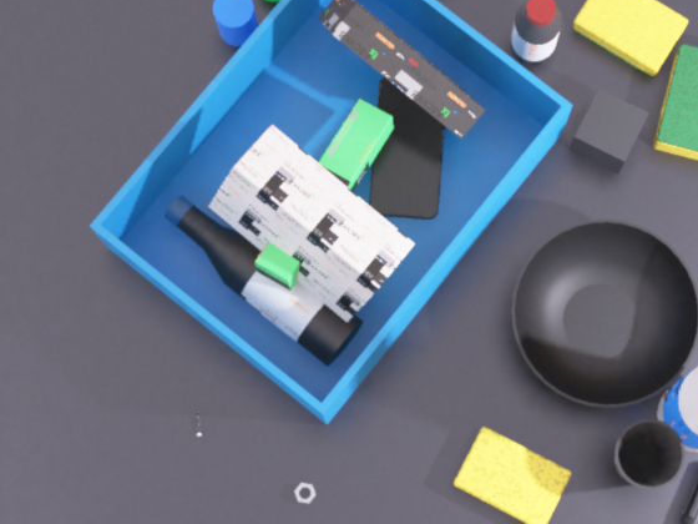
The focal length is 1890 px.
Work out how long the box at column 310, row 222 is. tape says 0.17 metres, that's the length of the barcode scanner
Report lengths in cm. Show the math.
Depth ≈ 185.3 cm
Edge pixels: (236, 162), (382, 284)
Size in the image = √((382 − 236)² + (284 − 162)²) = 190 px
True size = depth × size in the image ÷ focal length = 185.3 × 190 ÷ 1890 = 18.6 cm
